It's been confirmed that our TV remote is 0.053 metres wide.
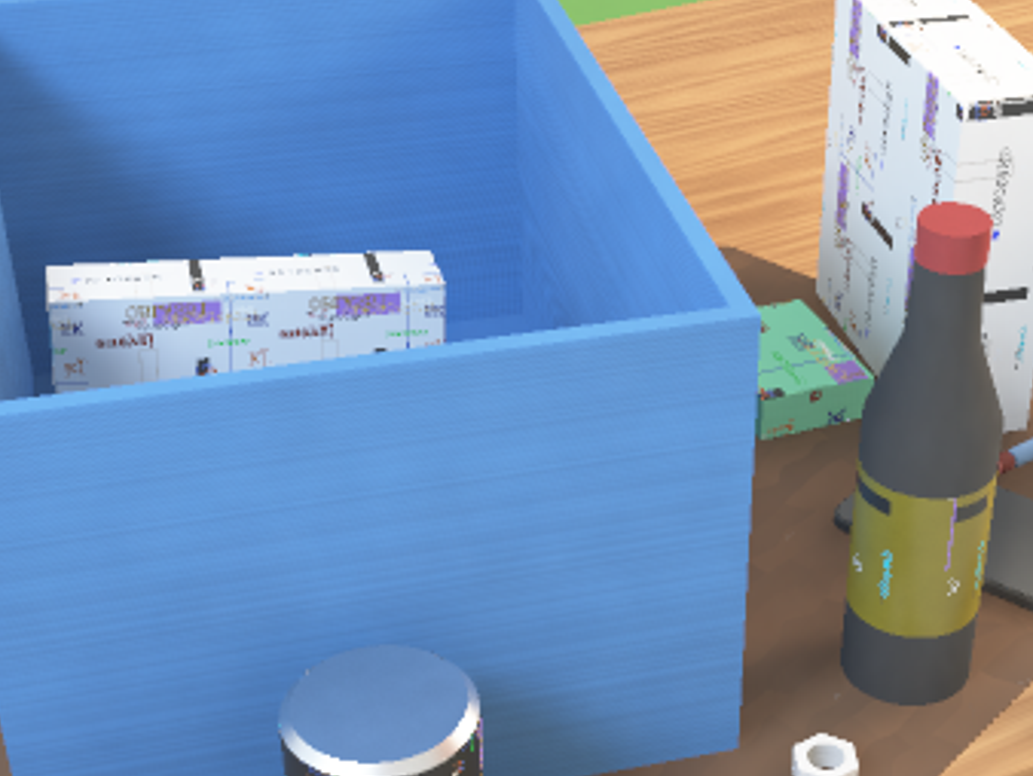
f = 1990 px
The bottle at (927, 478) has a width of 0.059 metres.
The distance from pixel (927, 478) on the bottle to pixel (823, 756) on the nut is 0.132 metres.
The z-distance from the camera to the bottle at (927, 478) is 0.829 metres.
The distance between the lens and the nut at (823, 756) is 0.863 metres.
